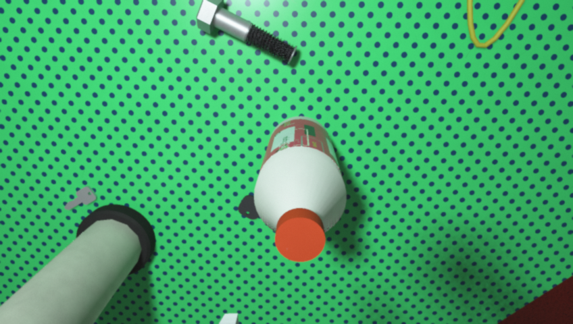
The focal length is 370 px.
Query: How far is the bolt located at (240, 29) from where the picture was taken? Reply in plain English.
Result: Relative to the camera, the bolt located at (240, 29) sits at a depth of 13.7 inches.
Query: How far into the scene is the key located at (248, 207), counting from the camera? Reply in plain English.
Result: The camera is separated from the key located at (248, 207) by 17 inches.
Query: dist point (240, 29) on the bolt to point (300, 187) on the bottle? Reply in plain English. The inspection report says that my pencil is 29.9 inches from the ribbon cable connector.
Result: Straight-line distance, point (240, 29) on the bolt to point (300, 187) on the bottle: 7.3 inches.
